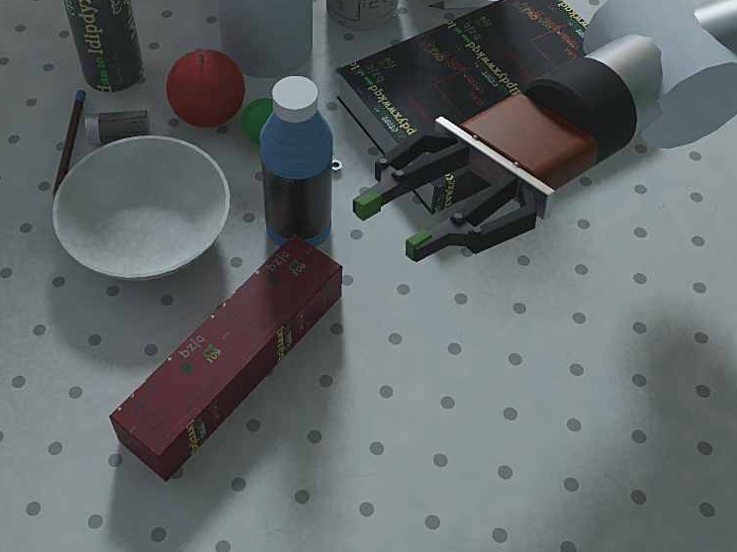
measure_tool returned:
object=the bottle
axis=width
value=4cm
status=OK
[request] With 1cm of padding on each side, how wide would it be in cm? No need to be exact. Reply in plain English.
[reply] That would be 6cm.
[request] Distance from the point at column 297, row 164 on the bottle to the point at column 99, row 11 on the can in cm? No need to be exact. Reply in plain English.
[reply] Going straight from the point at column 99, row 11 on the can to the point at column 297, row 164 on the bottle covers 19cm.
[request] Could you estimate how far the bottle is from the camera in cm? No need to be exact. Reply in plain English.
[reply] The range from the camera to the bottle is 56cm.
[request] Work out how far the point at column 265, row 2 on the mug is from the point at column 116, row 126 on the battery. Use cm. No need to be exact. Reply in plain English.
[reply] The segment joining the point at column 265, row 2 on the mug and the point at column 116, row 126 on the battery has a length of 13cm.
